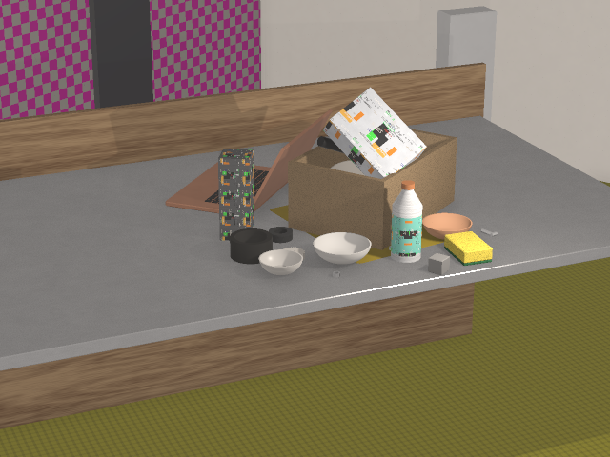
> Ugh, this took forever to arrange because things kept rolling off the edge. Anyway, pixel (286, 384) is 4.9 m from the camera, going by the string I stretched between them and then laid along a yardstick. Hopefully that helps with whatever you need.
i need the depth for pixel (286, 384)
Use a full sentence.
The distance from the camera to pixel (286, 384) is 4.9 m.
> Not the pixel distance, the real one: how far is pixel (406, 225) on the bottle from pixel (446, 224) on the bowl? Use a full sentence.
The segment joining pixel (406, 225) on the bottle and pixel (446, 224) on the bowl has a length of 0.3 m.
